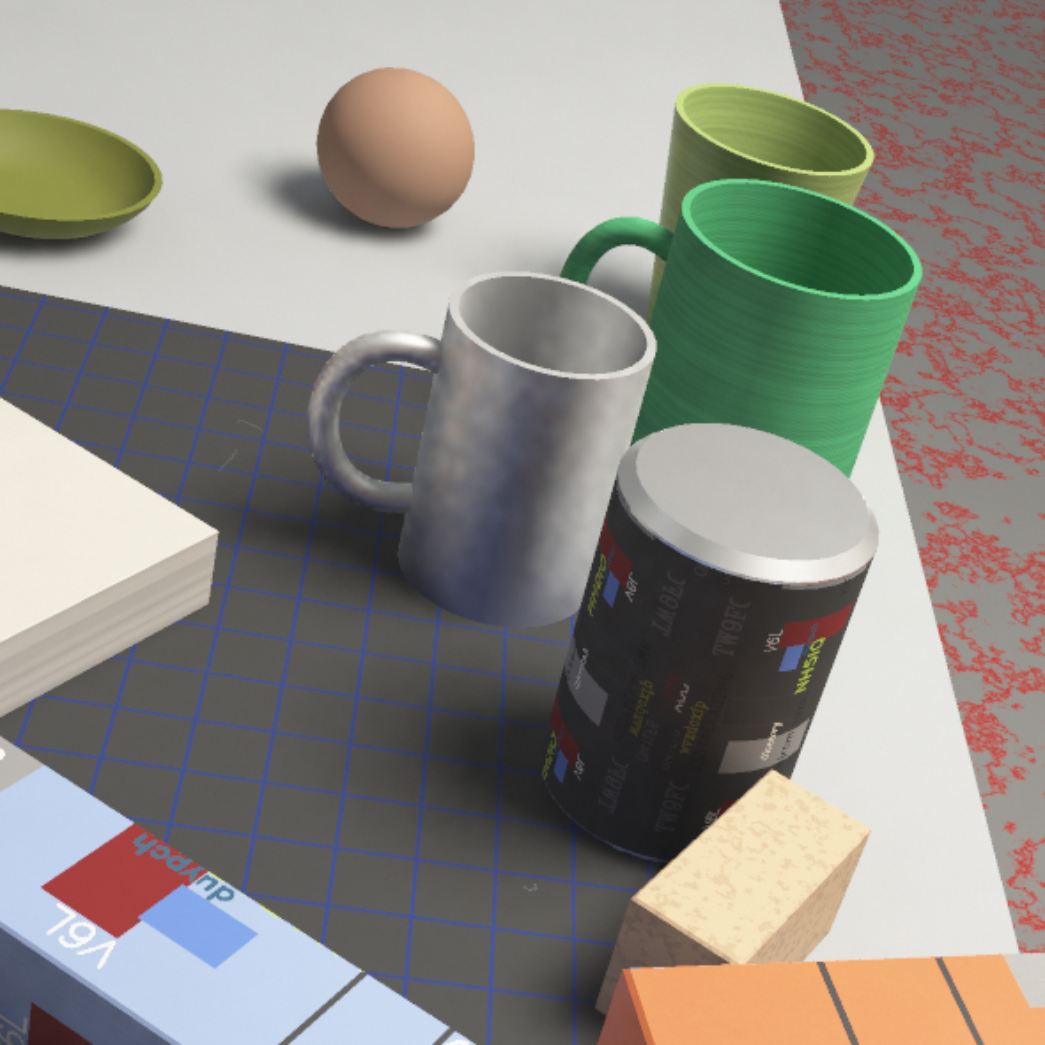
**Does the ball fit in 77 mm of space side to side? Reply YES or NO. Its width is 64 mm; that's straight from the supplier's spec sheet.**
YES

